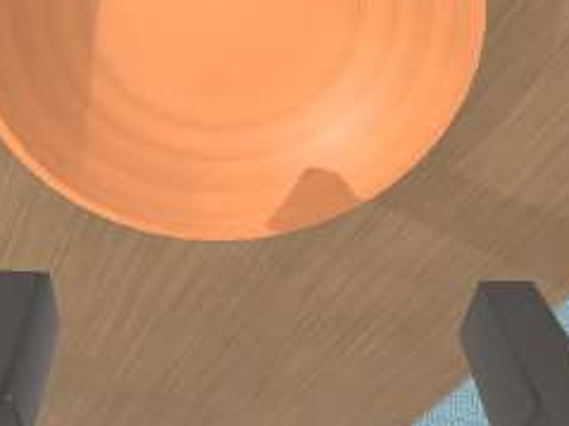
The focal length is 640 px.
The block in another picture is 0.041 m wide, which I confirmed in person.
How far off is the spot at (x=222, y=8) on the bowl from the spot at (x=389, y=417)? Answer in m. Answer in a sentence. The direct distance between the spot at (x=222, y=8) on the bowl and the spot at (x=389, y=417) works out to 0.22 m.
